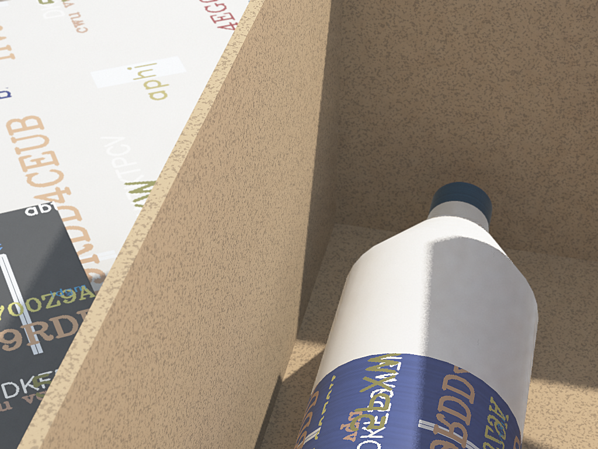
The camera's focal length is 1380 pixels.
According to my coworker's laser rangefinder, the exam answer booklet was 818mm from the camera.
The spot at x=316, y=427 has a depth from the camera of 522mm.
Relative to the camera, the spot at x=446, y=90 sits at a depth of 673mm.
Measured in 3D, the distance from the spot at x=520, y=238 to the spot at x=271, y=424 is 180mm.
